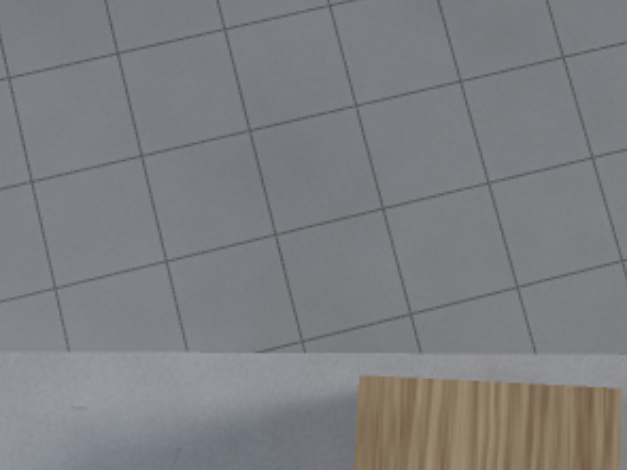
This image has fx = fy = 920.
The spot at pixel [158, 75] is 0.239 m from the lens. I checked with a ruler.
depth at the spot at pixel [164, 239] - 0.229 m.
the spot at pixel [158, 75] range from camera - 0.239 m.
